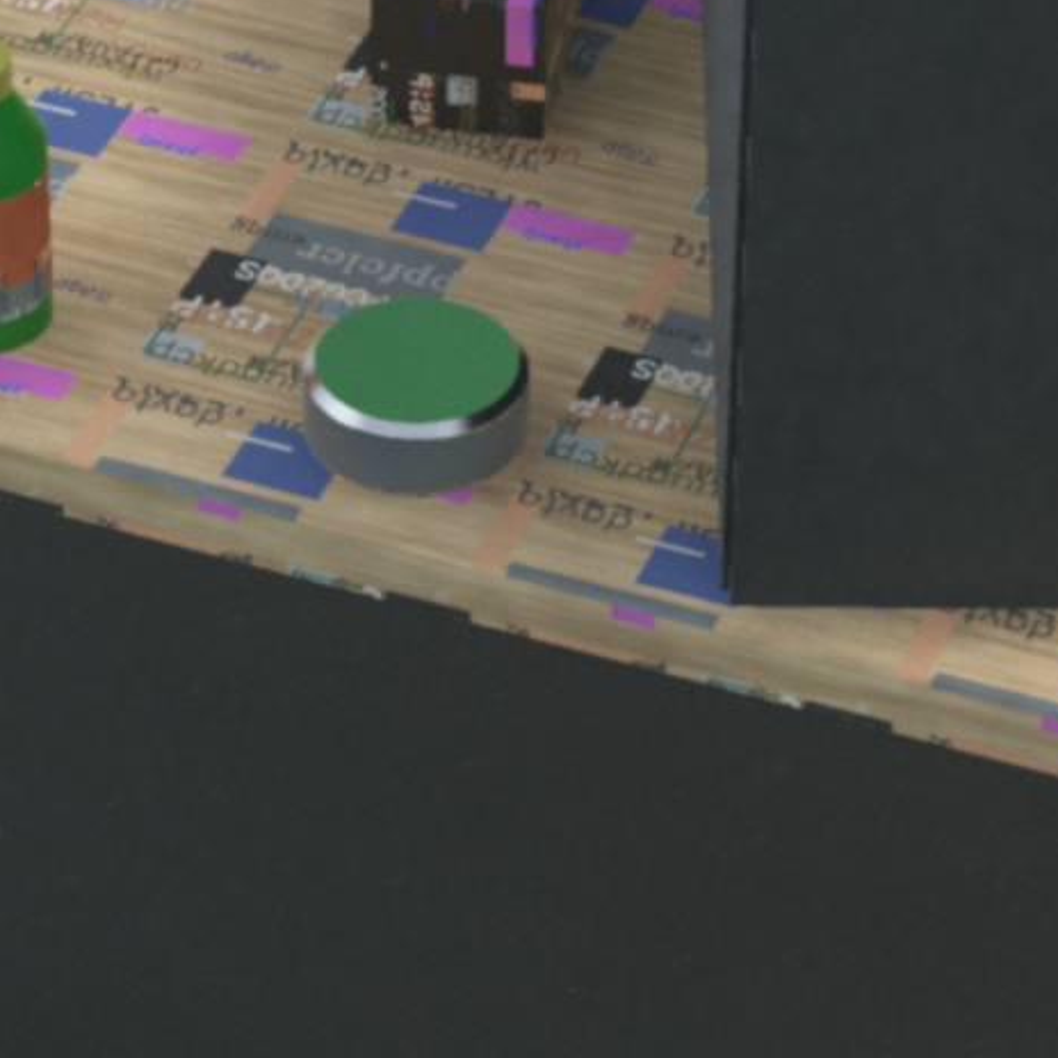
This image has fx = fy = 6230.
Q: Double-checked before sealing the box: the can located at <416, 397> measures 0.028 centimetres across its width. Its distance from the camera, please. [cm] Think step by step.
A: 0.028 centimetres can't be right, so I'll go by the picture.
Actual size ≈ 8.3 cm
Edge pixels: (304, 396), (527, 396)
Apparent size = 527 - 304 = 223 px
Depth = focal length * actual size / apparent size = 6230 * 8.3 / 223 = 231.9 cm
